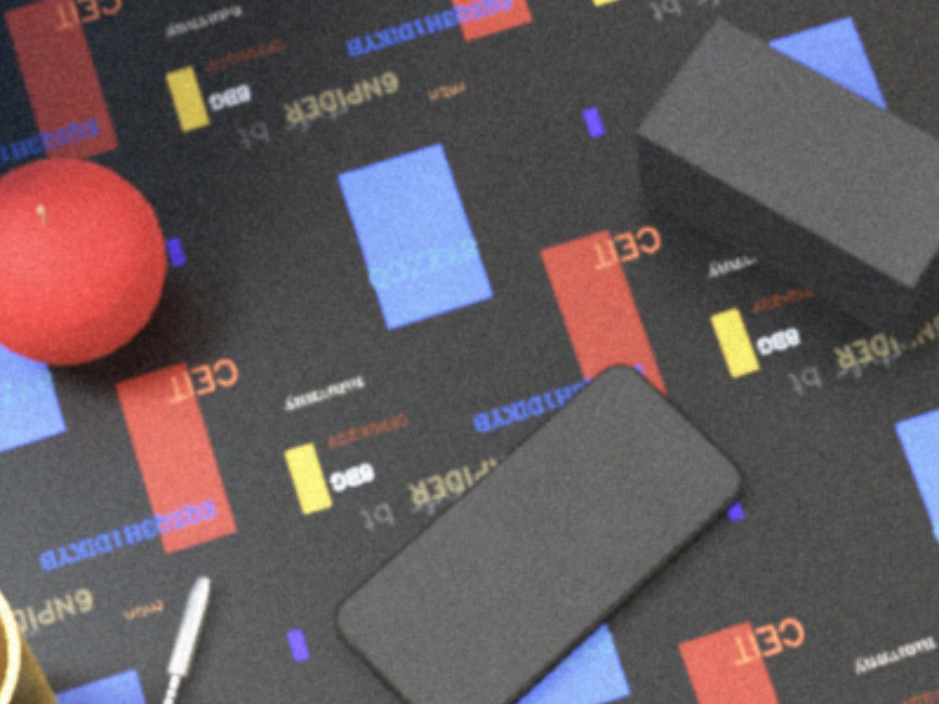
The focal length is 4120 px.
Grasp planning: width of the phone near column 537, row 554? 7 centimetres
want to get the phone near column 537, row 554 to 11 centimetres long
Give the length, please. 15 centimetres
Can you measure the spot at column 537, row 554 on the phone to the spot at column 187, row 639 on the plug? 13 centimetres
